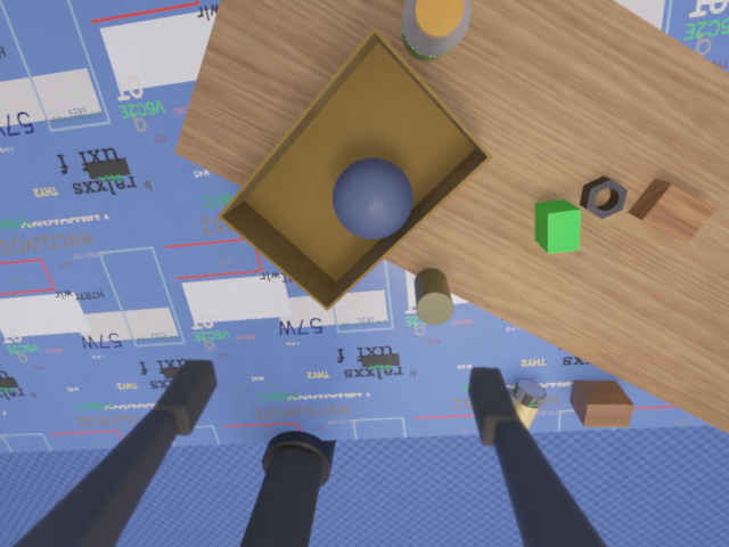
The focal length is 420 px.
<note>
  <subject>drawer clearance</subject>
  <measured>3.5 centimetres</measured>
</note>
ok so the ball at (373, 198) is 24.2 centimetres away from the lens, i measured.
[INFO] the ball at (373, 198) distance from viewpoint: 24.2 centimetres
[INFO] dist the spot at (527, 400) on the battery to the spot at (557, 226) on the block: 14.3 centimetres
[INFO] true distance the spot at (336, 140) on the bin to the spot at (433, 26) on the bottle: 10.5 centimetres
